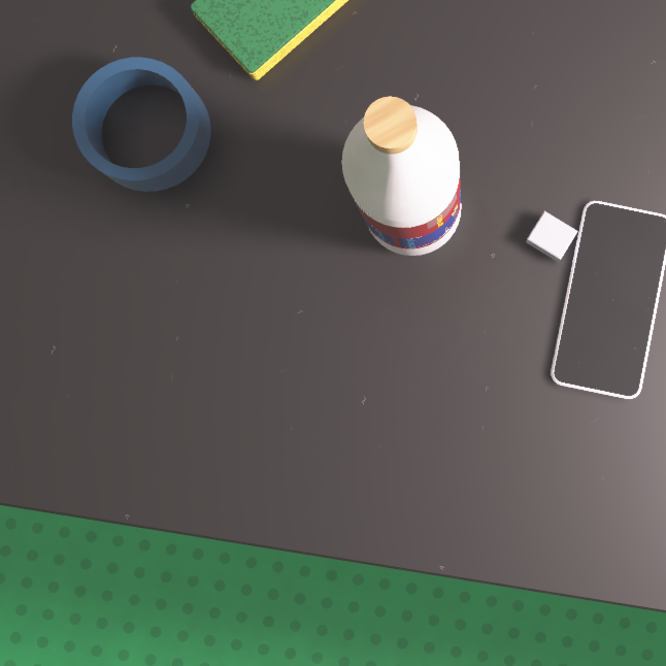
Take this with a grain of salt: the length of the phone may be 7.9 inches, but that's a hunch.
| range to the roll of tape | 41.9 inches |
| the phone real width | 2.7 inches |
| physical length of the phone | 5.7 inches |
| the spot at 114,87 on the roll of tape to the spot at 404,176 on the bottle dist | 13 inches |
